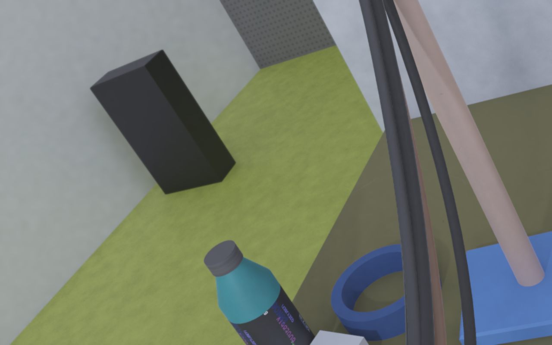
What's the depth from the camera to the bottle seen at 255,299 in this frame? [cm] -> 56.9
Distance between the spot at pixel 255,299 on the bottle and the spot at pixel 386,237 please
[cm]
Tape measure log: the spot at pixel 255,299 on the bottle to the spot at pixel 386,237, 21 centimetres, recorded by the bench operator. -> 21
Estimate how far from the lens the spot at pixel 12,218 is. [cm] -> 292.4
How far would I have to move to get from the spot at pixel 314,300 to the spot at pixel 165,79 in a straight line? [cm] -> 234.1
